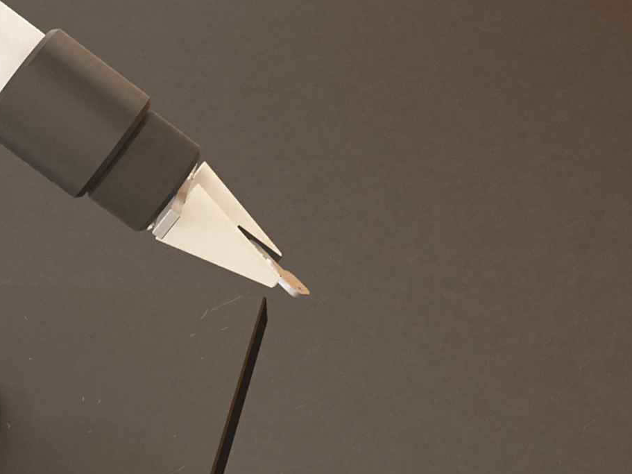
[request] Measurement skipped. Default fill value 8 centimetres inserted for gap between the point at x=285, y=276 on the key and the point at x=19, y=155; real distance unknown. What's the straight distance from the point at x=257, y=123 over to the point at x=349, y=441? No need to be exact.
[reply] Roughly 114 centimetres.
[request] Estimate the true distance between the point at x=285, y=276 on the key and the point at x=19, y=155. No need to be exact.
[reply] They're about 15 centimetres apart.
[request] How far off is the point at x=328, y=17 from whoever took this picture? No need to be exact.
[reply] It's 350 centimetres away.
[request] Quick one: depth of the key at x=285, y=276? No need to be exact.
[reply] The camera is 67 centimetres from the key at x=285, y=276.
